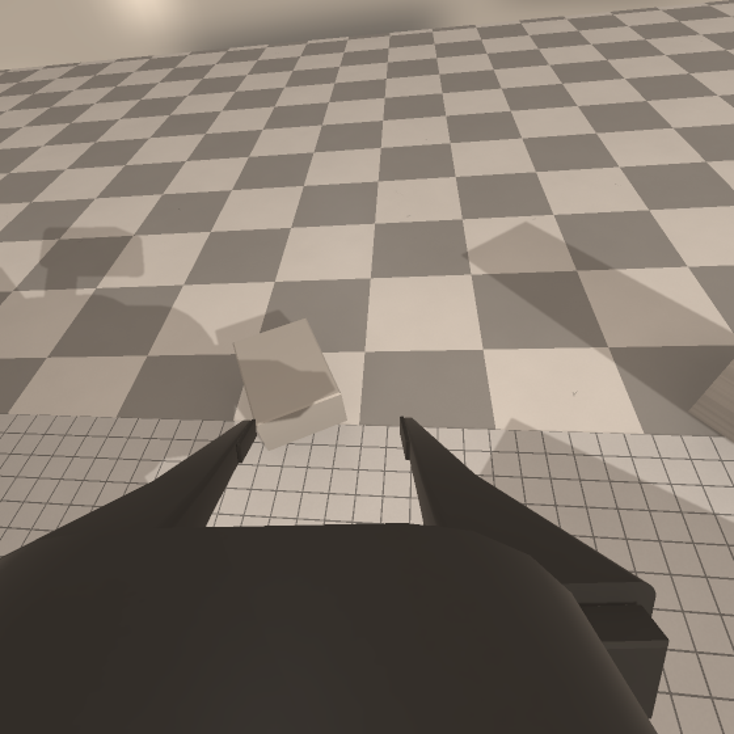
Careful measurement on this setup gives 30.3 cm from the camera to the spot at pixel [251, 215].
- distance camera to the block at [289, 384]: 17.3 cm.
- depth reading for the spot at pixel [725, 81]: 37.8 cm.
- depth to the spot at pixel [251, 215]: 30.3 cm.
